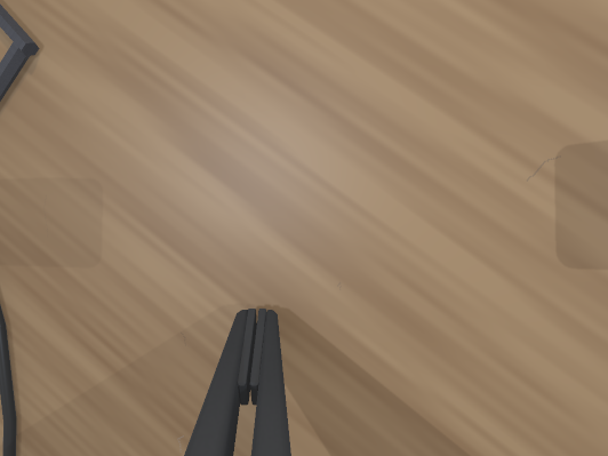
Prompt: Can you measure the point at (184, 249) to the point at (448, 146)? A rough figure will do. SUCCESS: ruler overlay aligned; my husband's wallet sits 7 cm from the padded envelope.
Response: I get 7 cm.

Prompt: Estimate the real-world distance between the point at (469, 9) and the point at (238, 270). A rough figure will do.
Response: approx 8 cm

